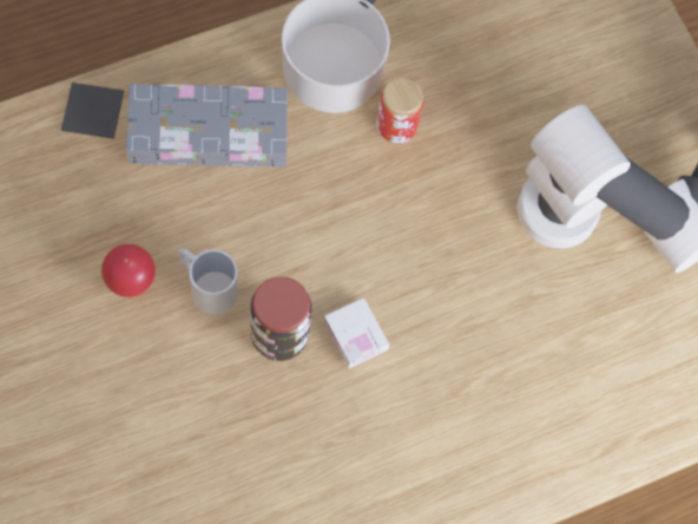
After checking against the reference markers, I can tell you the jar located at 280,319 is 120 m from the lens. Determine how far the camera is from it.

I think there's been a mix-up: it looks like 2.13 m, not 120 m.

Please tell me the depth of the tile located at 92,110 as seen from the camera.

2.39 m

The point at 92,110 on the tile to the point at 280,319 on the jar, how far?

0.52 m

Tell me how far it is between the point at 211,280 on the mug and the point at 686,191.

0.74 m

